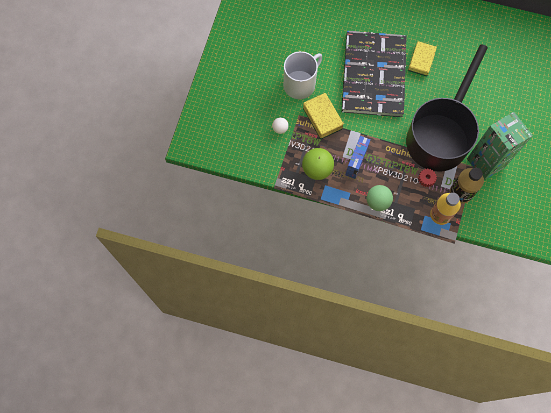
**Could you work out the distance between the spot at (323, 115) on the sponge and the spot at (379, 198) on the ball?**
0.28 metres

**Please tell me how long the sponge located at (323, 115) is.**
0.11 metres

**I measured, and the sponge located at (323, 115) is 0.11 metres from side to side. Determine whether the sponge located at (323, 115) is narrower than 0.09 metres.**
no

